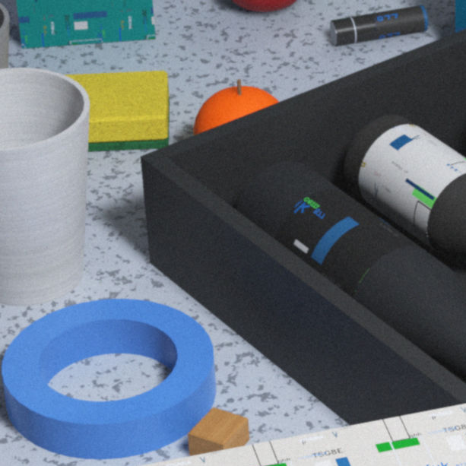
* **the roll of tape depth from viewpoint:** 1.36 m.
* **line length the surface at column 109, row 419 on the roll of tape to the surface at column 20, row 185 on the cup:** 0.16 m.
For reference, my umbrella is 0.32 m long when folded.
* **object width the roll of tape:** 0.11 m.
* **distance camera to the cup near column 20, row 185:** 1.42 m.
